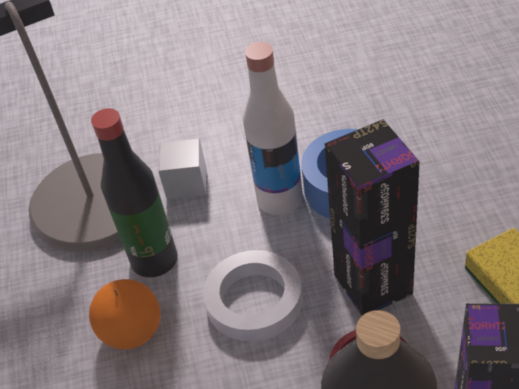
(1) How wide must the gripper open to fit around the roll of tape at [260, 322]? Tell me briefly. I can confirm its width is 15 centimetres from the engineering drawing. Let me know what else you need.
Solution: From what you told me, 15 centimetres.
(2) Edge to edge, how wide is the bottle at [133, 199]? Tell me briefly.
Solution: 7.8 centimetres
